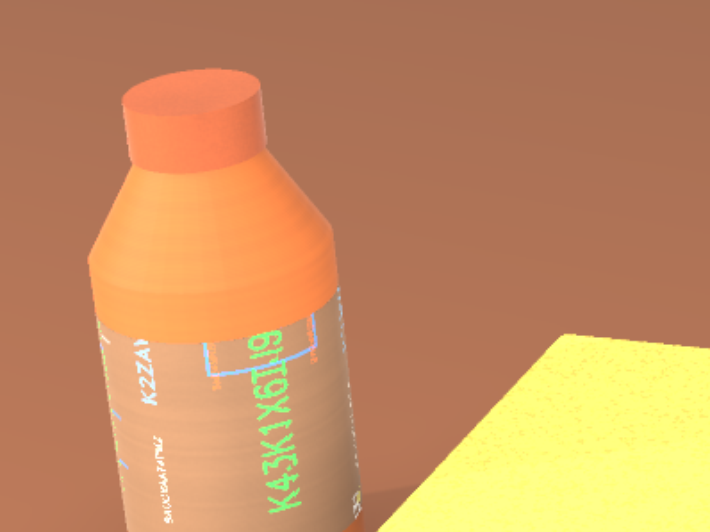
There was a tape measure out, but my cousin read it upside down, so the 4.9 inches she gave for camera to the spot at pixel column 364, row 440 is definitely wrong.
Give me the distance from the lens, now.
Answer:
~28.2 inches
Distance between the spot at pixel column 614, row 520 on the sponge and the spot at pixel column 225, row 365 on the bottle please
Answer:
~3.5 inches
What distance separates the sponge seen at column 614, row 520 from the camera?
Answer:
~23.6 inches
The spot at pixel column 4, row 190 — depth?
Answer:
~35.9 inches
